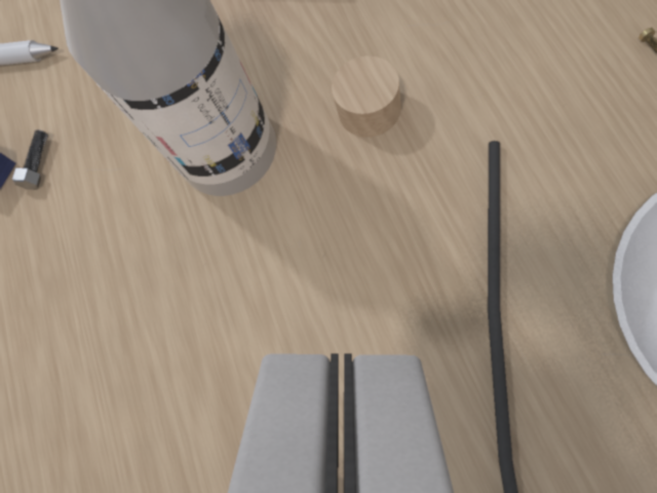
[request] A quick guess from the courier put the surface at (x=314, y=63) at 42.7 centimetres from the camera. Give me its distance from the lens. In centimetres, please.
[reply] That's 32.1 centimetres.
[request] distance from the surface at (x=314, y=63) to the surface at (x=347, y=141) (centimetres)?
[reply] approx 5.6 centimetres
